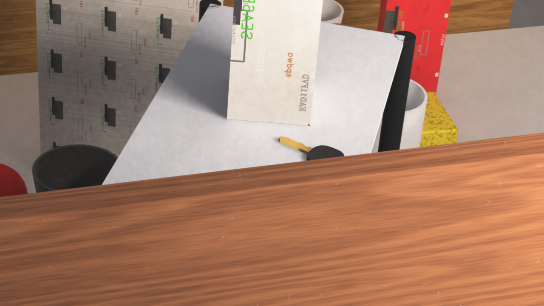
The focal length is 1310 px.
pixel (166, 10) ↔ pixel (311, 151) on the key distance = 41 cm.
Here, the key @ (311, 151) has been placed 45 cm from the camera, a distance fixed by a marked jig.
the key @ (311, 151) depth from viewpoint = 45 cm.
